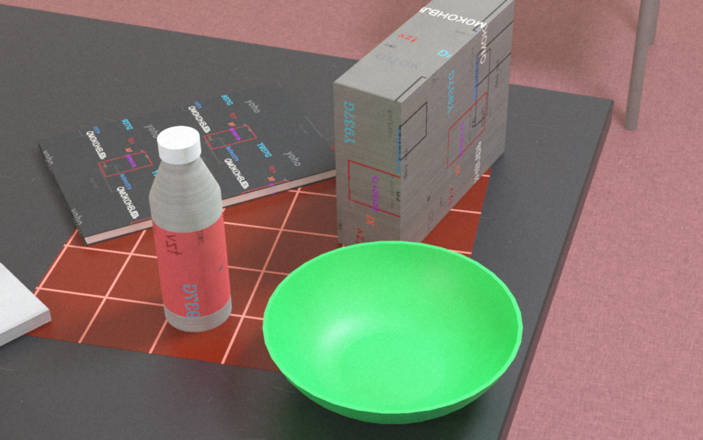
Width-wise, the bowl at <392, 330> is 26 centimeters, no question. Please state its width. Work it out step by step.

Physical size = 26.0 cm (given)
Answer: 26.0 cm
